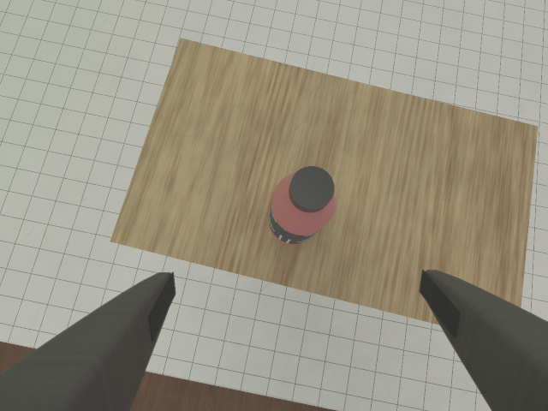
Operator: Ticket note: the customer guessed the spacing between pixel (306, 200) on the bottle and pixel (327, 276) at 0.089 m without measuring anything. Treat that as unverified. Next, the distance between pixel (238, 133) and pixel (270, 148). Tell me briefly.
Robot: ~0.04 m
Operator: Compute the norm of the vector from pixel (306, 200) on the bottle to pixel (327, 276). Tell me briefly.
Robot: Approximately 0.161 m.
